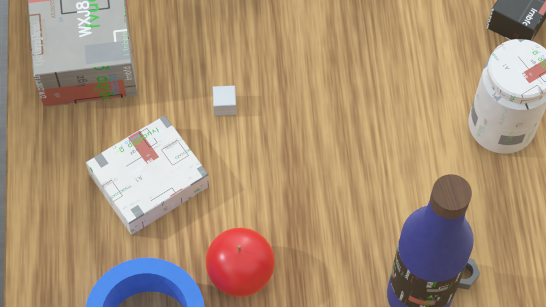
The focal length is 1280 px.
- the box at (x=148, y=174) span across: 3.6 inches
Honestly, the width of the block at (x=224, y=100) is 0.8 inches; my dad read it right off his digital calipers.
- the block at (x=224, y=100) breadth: 0.8 inches
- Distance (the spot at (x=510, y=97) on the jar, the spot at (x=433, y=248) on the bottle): 7.2 inches
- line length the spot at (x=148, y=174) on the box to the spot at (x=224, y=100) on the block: 4 inches
